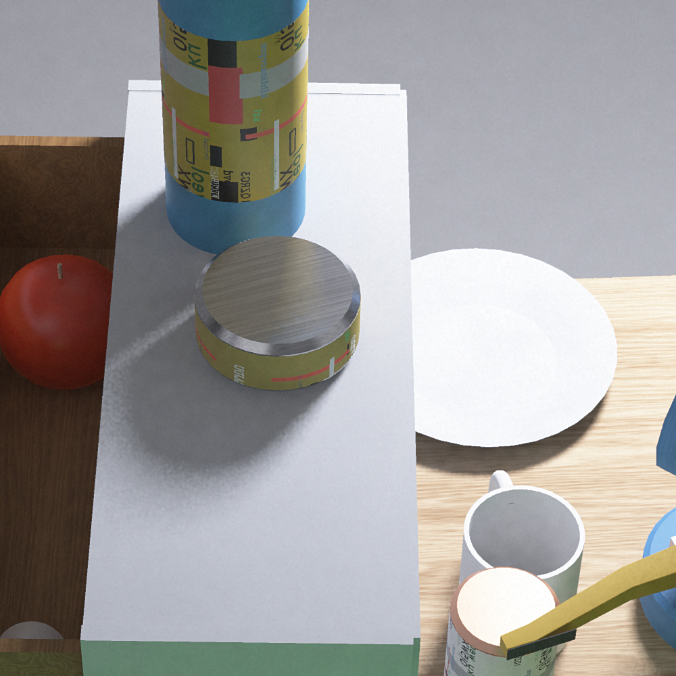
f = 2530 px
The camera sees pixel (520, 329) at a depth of 1.81 m.
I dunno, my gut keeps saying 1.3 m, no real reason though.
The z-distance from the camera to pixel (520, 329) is 1.81 m.
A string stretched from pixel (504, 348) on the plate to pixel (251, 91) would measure 0.57 m.
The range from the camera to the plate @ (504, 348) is 1.8 m.
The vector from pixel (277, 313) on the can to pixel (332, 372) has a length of 0.04 m.
